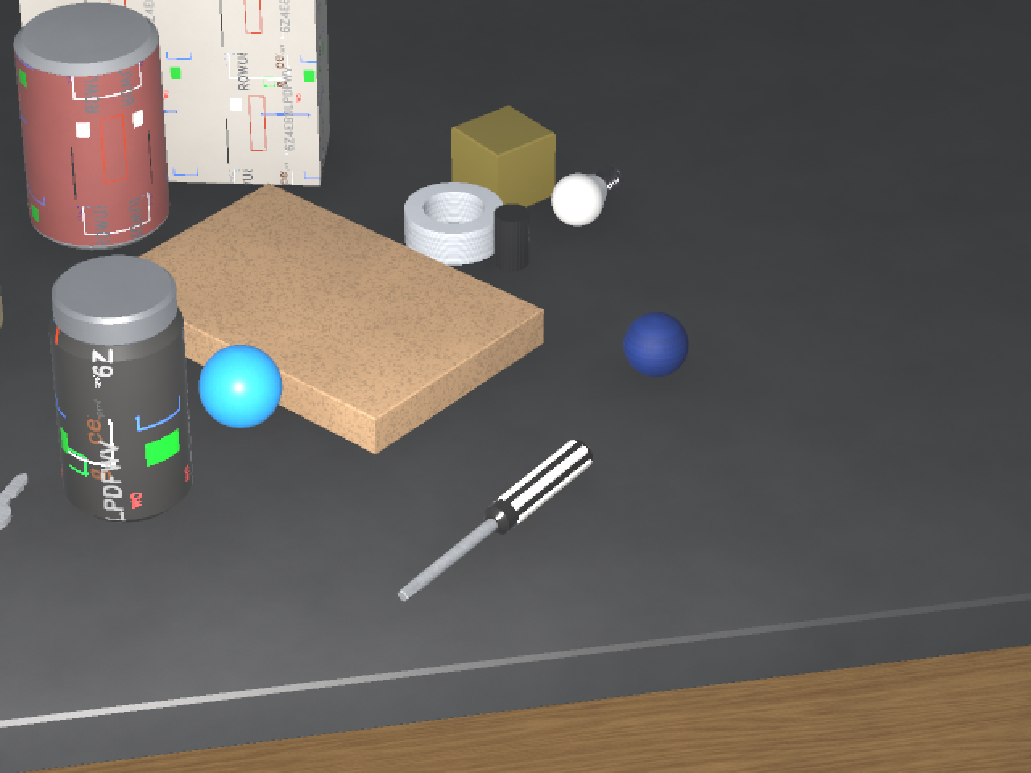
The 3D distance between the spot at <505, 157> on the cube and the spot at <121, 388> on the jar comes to 0.33 meters.
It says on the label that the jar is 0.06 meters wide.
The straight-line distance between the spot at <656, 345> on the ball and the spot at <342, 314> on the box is 0.16 meters.
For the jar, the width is 0.06 meters.
